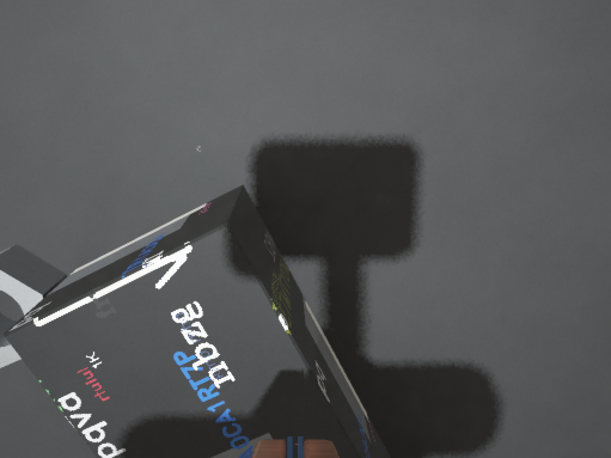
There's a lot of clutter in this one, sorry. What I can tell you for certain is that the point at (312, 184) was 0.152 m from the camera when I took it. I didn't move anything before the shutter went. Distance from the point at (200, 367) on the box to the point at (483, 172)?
0.103 m
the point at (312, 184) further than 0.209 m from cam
no
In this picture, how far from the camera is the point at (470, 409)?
0.178 m
